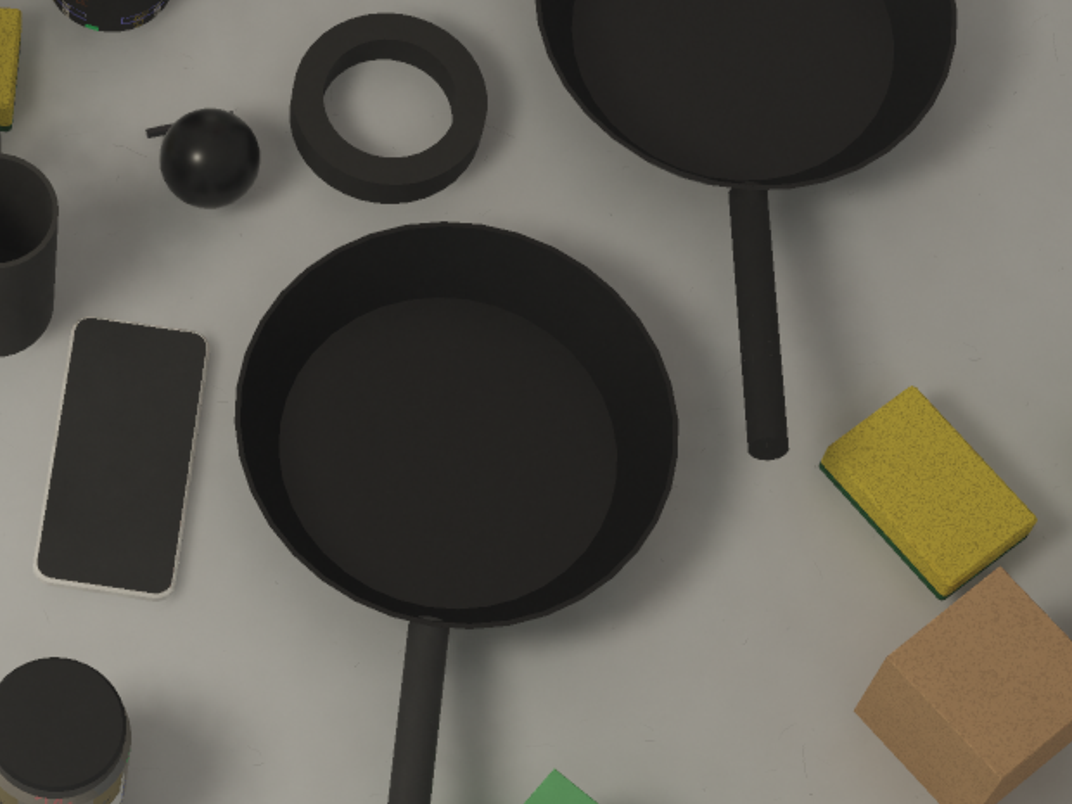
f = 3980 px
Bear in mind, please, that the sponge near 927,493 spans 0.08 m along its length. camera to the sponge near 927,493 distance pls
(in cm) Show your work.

Actual span ≈ 8.0 cm (given)
Opposite edges: (863, 422), (991, 562)
Span in the image = √((991 - 863)² + (562 - 422)²) = 190 px
Depth = focal length · actual span / span in the image = 3980 · 8.0 / 190 = 167.6 cm
